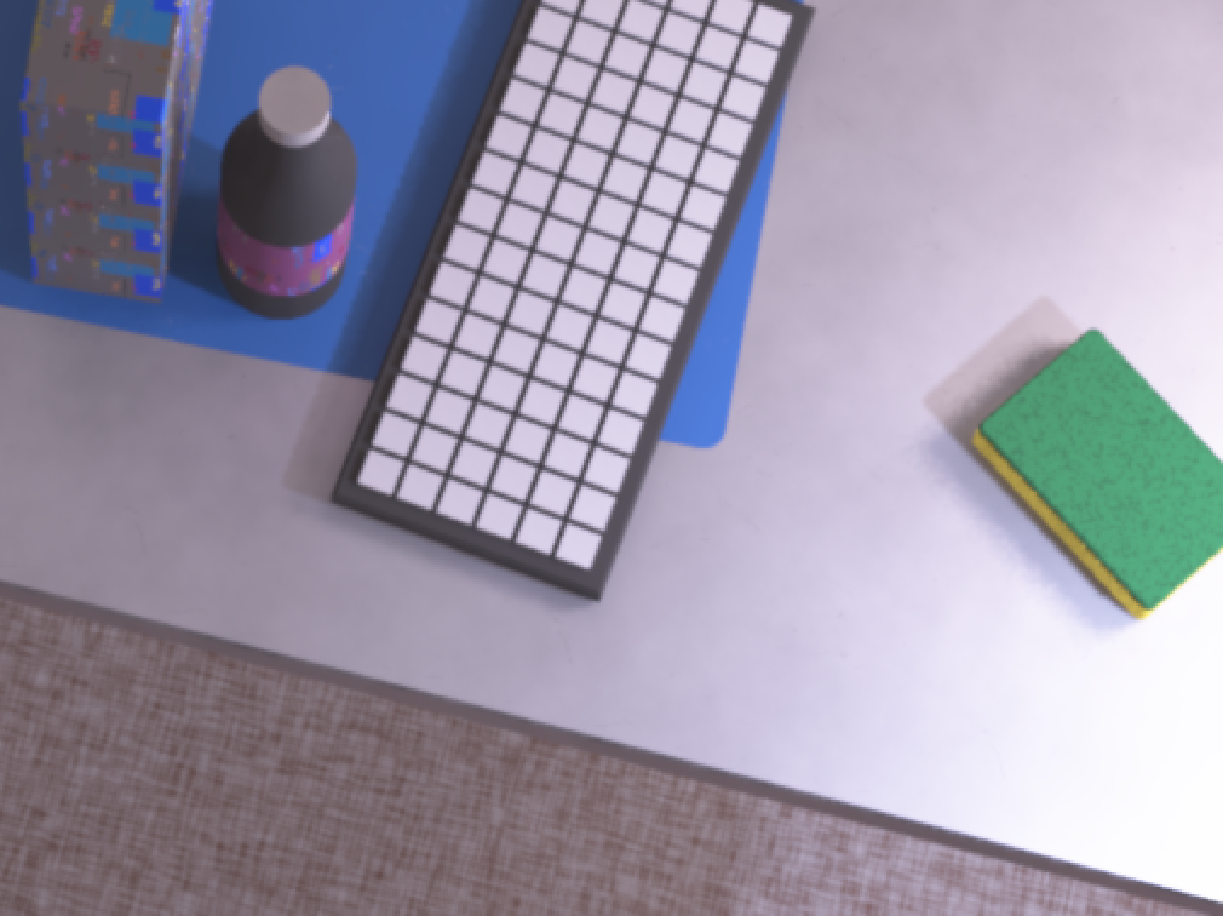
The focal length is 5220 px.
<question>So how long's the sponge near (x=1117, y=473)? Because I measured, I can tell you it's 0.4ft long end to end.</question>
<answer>0.4ft.</answer>
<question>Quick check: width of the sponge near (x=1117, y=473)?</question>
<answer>0.3ft.</answer>
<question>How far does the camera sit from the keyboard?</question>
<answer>8.6ft.</answer>
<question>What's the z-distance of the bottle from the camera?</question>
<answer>8.1ft.</answer>
